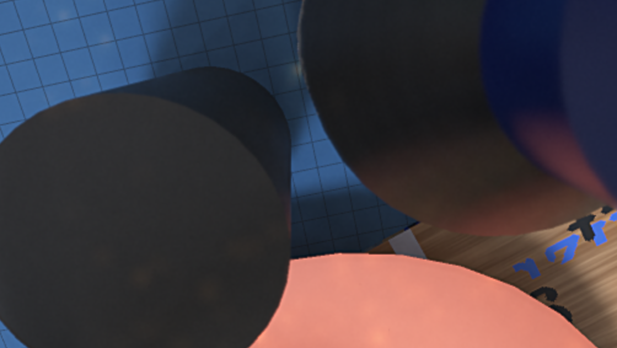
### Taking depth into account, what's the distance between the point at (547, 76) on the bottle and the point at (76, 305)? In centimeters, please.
7.7

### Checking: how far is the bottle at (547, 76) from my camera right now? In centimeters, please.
3.1

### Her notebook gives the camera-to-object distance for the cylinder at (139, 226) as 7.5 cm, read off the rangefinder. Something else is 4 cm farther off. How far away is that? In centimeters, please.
11.5

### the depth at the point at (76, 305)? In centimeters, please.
7.8

